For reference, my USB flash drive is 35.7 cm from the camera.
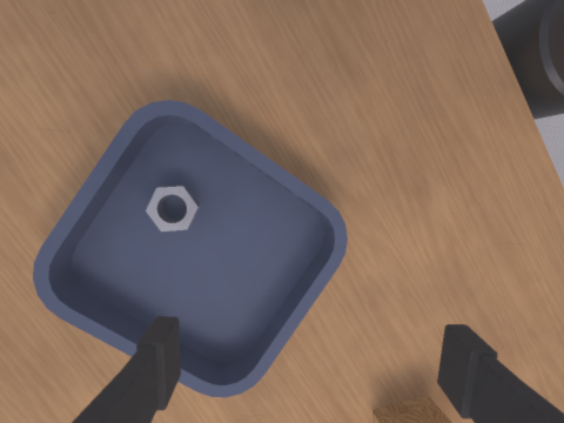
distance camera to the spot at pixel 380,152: 21.1 cm
